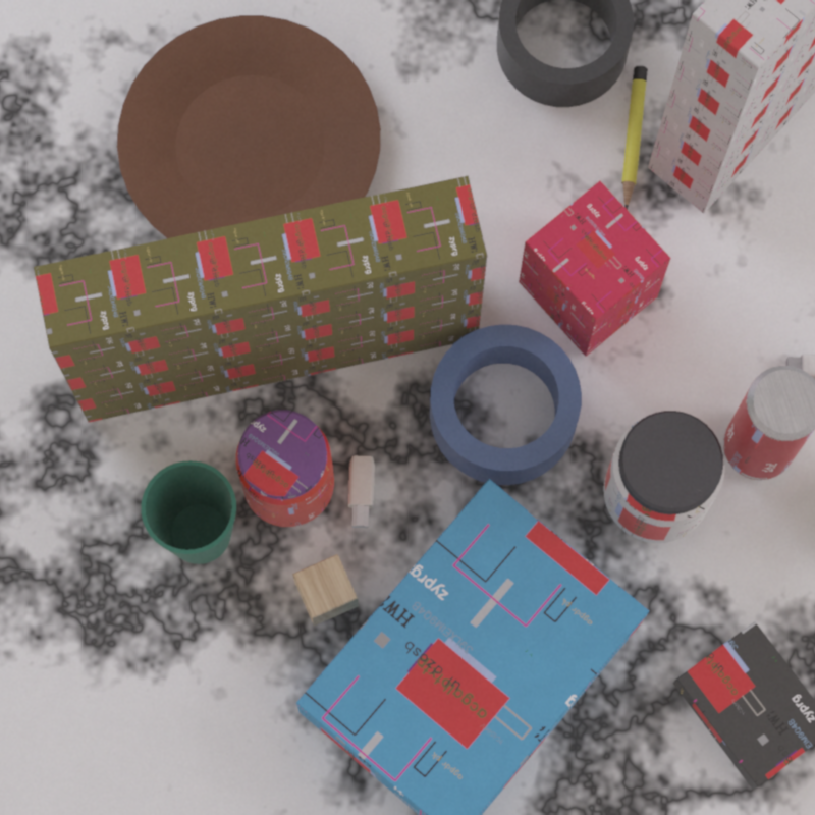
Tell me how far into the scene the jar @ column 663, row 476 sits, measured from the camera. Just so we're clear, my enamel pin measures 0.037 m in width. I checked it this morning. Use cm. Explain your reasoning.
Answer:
Actual span ≈ 7.5 cm
Edge pixels: (617, 448), (711, 505)
Span in pixels = sqrt((711 - 617)^2 + (505 - 448)^2) = 110 px
Focal length ≈ 2410 px
Depth = focal length * actual span / span in pixels = 2410 * 7.5 / 110 = 164.3 cm
